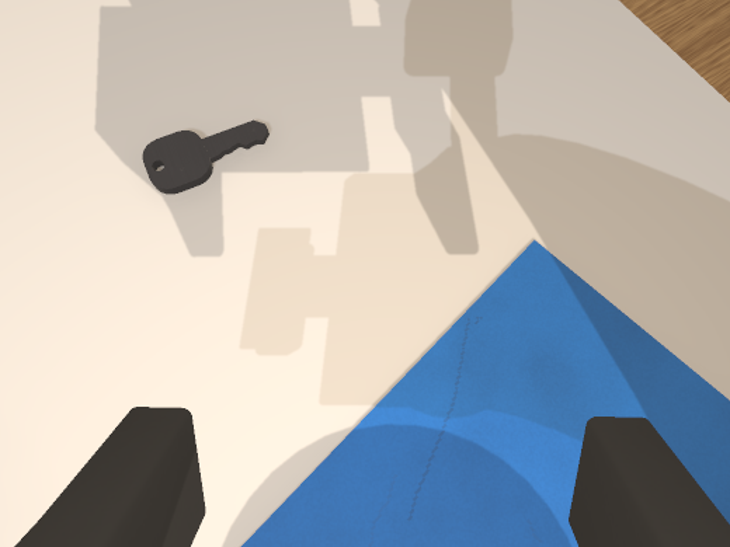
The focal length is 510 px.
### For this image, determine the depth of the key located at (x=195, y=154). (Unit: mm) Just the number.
169

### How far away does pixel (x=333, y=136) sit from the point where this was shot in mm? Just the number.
175

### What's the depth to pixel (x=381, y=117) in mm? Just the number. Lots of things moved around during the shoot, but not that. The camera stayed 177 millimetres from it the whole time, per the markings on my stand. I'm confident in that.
177

